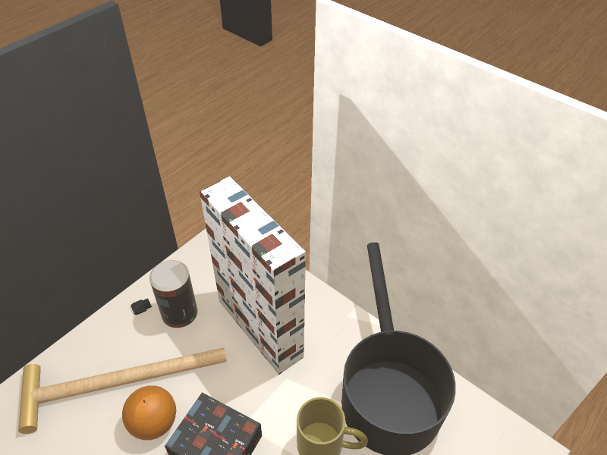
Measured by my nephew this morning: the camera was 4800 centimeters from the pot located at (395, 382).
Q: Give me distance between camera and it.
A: I think there's been a mix-up: it looks like 95.7 centimeters, not 4800 centimeters.
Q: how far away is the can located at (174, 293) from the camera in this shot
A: About 94.8 centimeters
